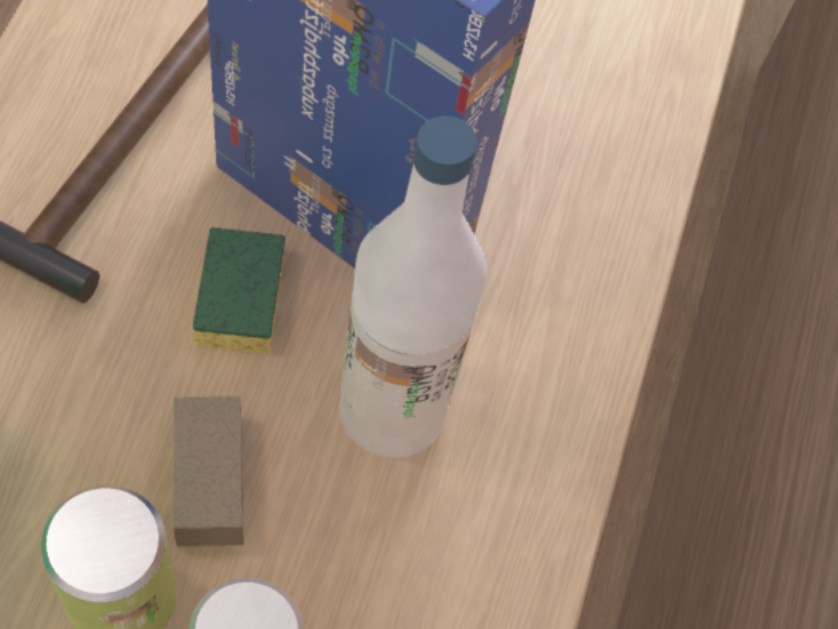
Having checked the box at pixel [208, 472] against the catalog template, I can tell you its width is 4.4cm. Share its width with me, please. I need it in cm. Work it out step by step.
True span: about 4.4 cm (given)
Answer: 4.4 cm
